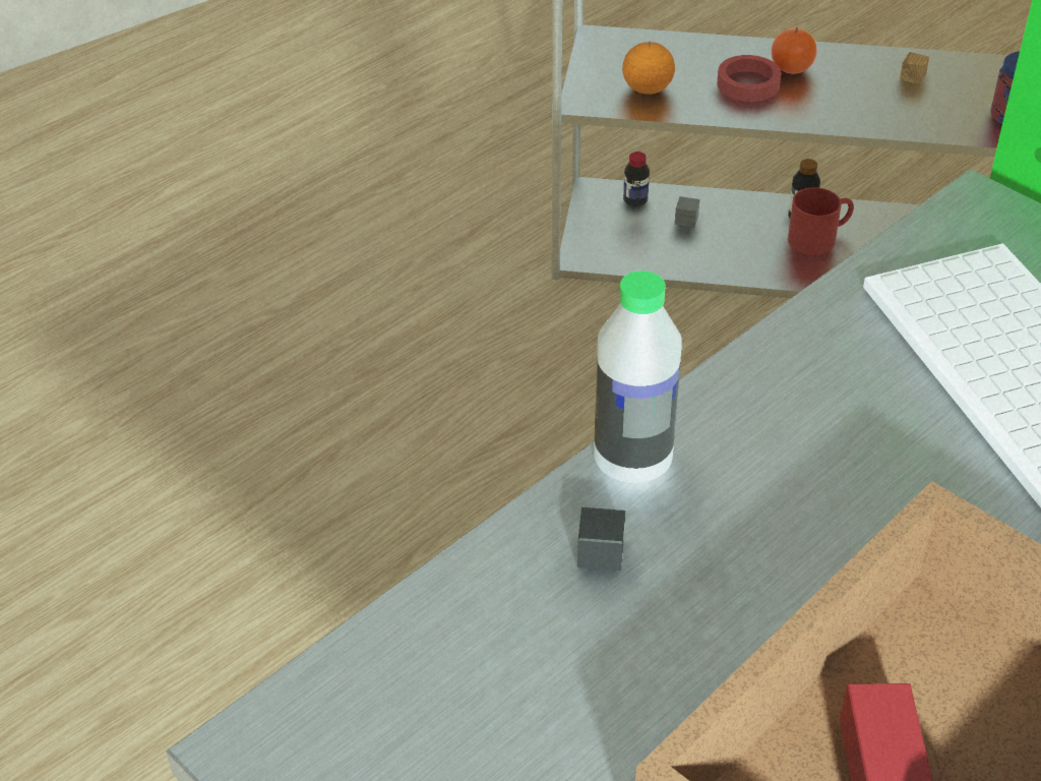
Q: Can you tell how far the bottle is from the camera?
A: Roughly 1080 millimeters.
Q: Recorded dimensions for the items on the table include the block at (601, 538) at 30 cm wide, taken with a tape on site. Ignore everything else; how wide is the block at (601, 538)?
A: It looks closer to 30 millimeters, so I'd double-check that 30 cm.
